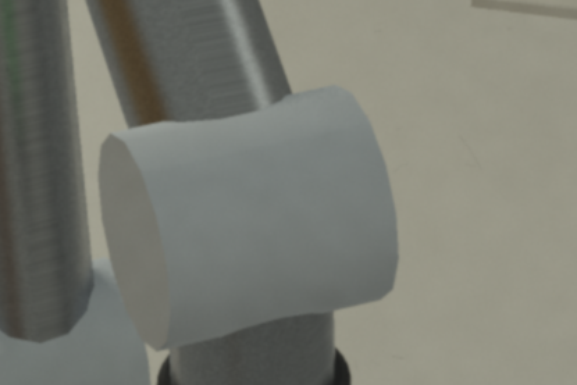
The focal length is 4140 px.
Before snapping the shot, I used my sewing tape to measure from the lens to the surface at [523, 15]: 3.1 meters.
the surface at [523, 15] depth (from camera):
3.1 meters
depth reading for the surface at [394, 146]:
3 meters
